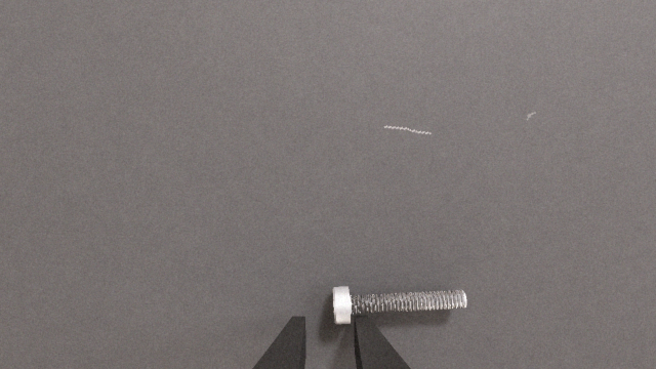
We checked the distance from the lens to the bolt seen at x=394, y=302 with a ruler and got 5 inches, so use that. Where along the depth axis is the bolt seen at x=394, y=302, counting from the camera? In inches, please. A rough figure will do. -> 5 inches
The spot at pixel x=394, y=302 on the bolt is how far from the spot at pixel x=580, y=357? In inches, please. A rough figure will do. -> 3 inches
